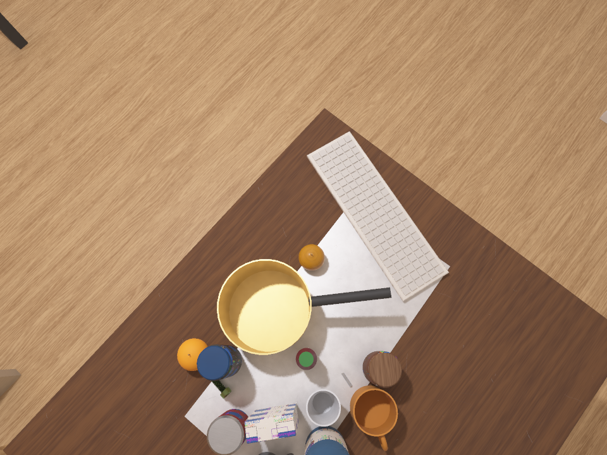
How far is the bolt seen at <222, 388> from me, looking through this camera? roughly 98.7 centimetres
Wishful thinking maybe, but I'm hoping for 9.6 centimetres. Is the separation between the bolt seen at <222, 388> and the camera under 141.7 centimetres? yes
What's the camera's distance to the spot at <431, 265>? roughly 105.4 centimetres
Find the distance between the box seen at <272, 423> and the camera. roughly 82 centimetres
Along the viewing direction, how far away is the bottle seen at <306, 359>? roughly 90.9 centimetres
